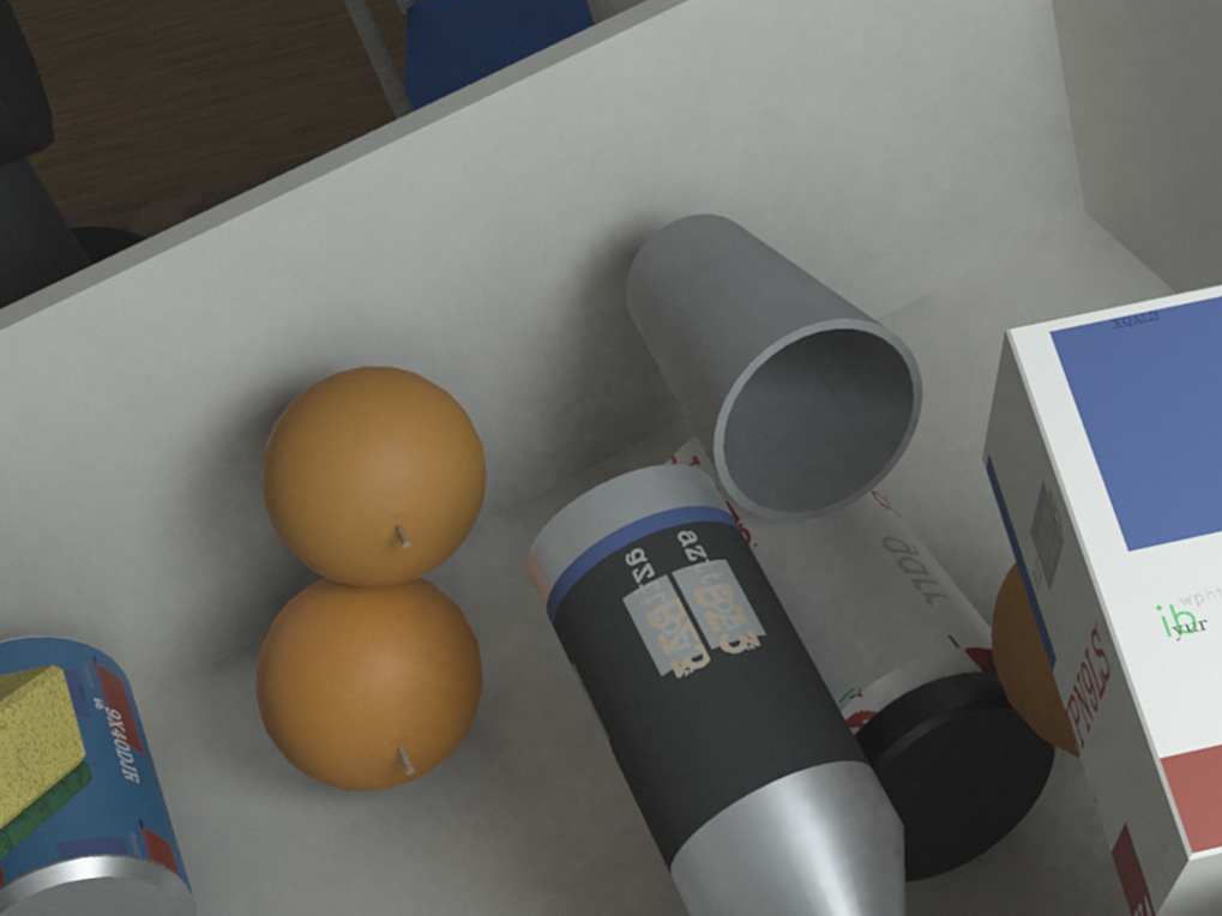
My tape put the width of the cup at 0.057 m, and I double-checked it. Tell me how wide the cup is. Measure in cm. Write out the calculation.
Physical size: about 5.7 cm (from the question)
No estimate is needed, so the answer is 5.7 cm.
